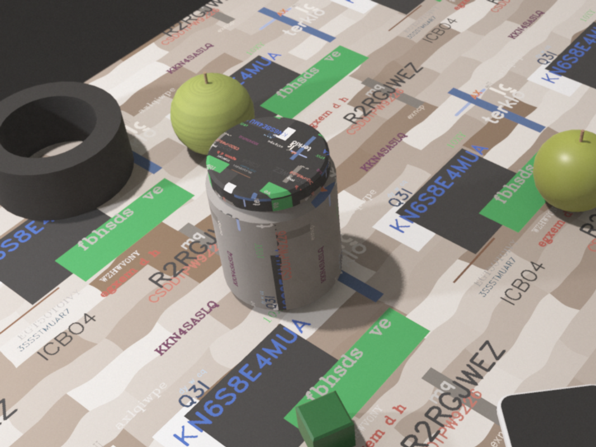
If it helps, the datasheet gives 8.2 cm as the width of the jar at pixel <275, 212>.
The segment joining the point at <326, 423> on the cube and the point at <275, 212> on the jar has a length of 13.2 cm.
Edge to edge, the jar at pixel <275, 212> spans 8.2 cm.
